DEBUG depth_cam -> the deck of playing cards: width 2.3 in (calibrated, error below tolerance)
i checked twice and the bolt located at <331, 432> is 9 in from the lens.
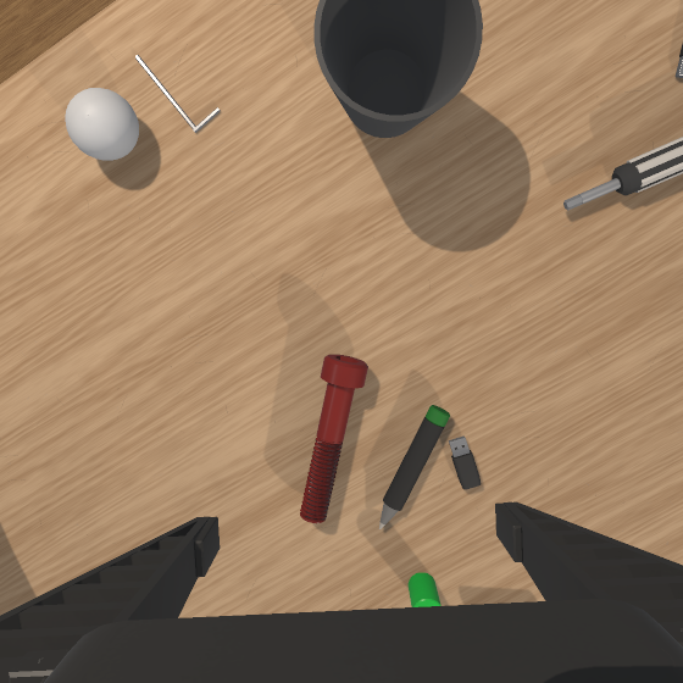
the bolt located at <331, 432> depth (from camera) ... 9 in.
